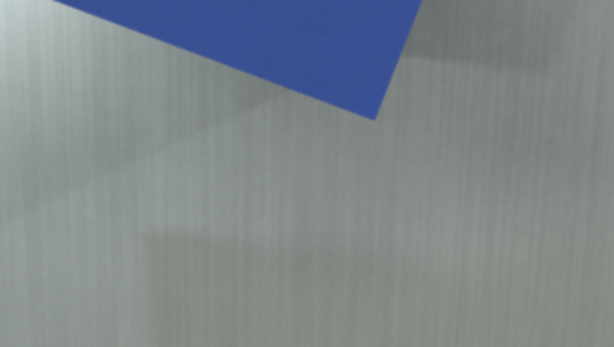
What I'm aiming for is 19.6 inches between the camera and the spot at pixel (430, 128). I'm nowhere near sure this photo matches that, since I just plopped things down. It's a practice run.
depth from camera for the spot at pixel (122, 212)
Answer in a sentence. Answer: The camera is 6.8 inches from the spot at pixel (122, 212).
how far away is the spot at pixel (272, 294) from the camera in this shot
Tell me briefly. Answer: 6.9 inches or so.
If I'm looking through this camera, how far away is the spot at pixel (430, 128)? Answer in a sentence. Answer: I'd estimate 6.6 inches.
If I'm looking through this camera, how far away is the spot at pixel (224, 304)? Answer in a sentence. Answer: I'd estimate 7 inches.
